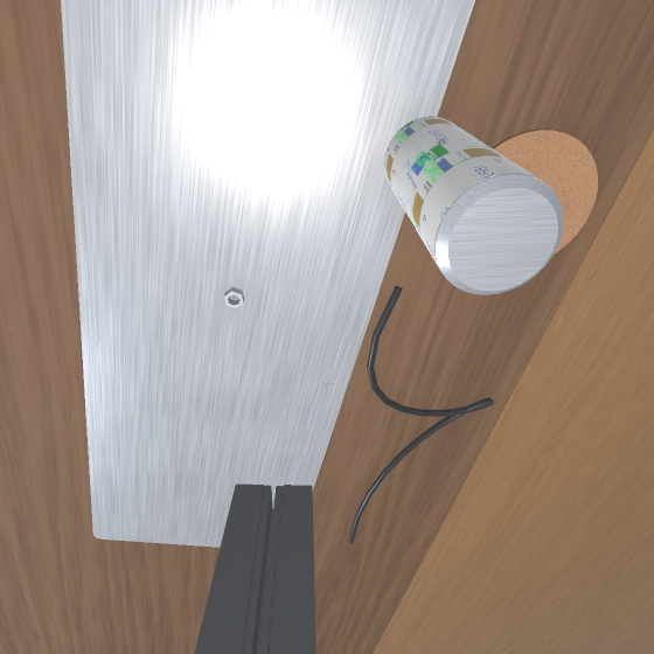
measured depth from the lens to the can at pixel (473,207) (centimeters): 18
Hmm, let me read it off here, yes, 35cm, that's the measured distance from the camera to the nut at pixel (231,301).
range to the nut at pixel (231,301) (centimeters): 35
